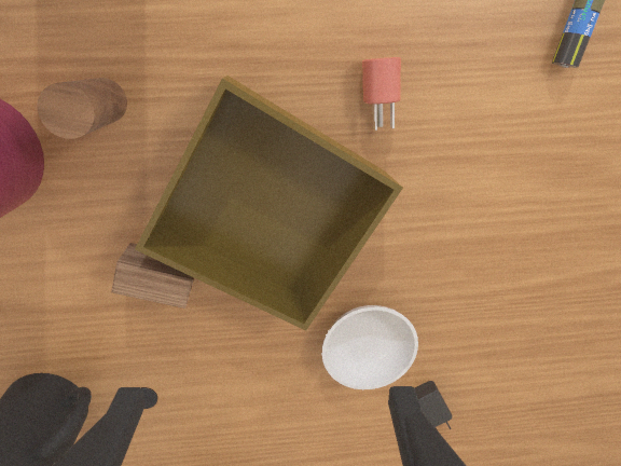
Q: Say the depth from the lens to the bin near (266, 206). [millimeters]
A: Maybe 365 mm.
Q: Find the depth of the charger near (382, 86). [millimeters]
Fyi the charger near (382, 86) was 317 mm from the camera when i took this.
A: The camera is 317 mm from the charger near (382, 86).
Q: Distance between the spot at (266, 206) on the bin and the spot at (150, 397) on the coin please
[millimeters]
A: 211 mm
